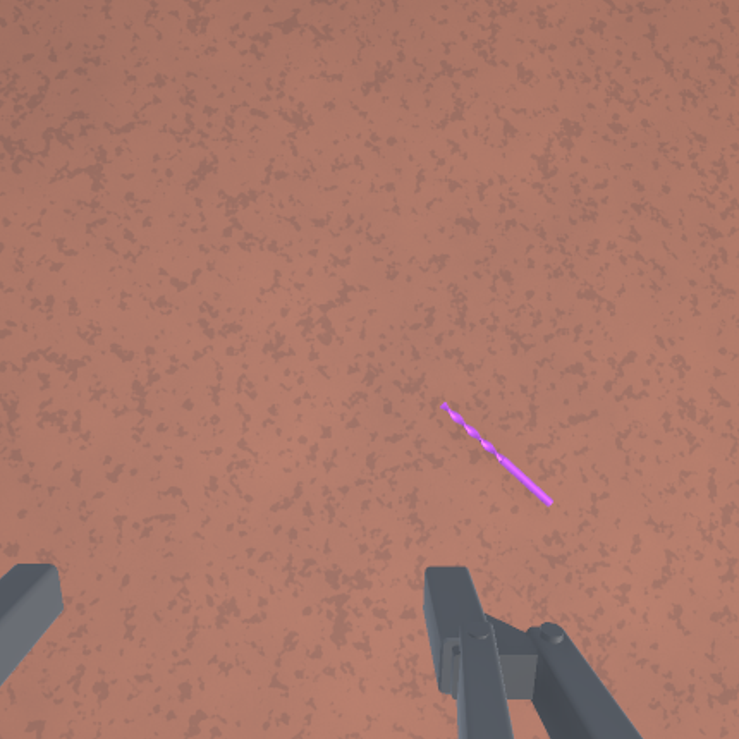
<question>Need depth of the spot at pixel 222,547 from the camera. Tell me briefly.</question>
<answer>Estimated at 0.192 m.</answer>
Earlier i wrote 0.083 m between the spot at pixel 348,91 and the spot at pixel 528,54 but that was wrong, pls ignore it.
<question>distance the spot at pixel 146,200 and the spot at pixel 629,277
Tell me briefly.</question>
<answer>I'd say 0.198 m.</answer>
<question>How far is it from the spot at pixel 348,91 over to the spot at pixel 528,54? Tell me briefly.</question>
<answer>That's roughly 0.082 m.</answer>
